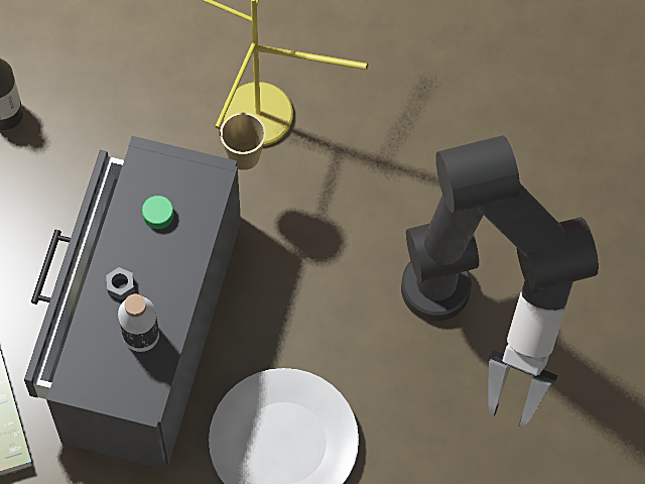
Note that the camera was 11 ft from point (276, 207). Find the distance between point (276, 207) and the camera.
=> 11 ft.
